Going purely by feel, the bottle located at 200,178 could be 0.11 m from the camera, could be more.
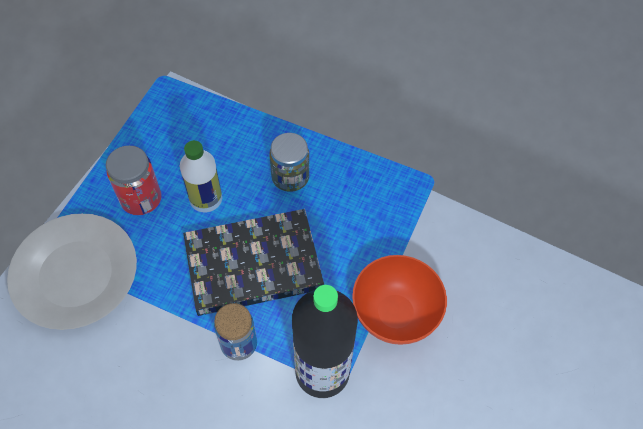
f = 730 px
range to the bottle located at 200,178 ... 1.22 m.
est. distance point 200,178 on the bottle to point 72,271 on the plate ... 0.28 m.
